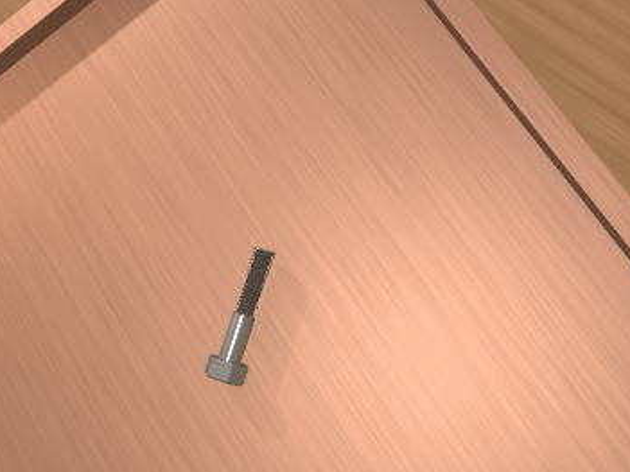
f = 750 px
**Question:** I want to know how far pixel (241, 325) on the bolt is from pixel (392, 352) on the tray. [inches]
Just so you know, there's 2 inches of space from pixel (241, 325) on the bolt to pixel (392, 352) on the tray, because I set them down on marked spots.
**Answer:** 2 inches

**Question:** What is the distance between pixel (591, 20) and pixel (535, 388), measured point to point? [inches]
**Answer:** 4.8 inches

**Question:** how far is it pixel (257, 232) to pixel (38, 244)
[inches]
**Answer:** 3.4 inches

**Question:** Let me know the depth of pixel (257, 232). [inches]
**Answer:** 10.4 inches

